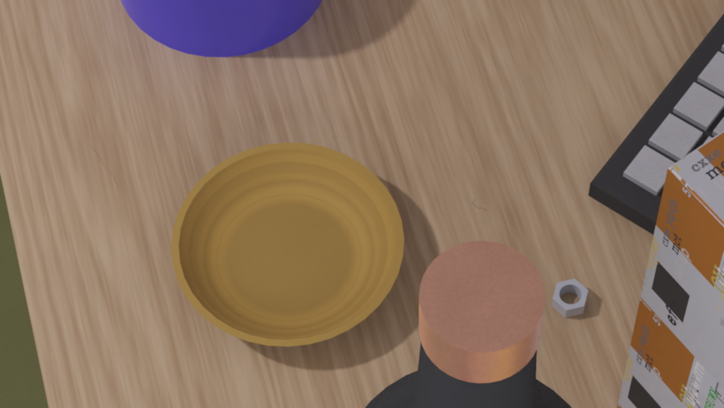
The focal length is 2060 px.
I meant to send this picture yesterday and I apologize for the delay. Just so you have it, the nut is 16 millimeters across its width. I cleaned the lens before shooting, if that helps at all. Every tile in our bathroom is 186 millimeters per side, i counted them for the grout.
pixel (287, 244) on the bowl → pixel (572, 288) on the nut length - 144 millimeters
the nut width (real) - 16 millimeters
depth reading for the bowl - 1042 millimeters
